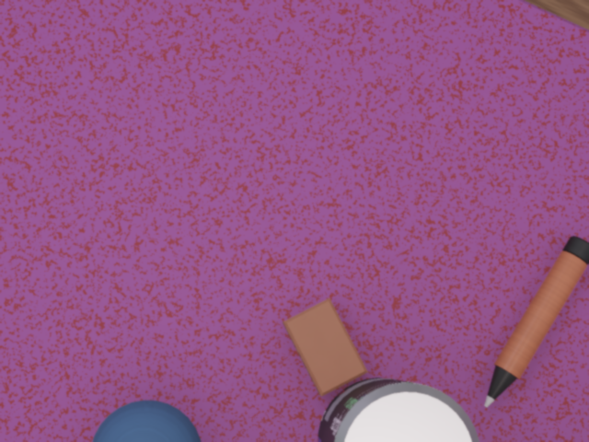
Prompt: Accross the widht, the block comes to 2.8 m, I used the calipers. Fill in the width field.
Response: That 2.8 m doesn't fit this picture. I'd estimate 2.8cm.

